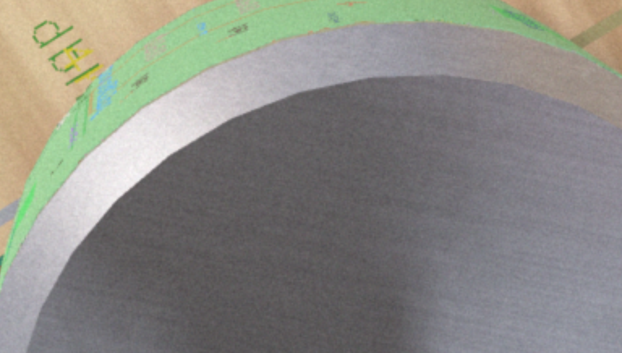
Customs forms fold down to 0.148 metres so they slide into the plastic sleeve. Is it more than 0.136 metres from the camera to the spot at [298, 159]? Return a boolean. false
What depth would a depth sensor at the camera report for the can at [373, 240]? 0.112 metres
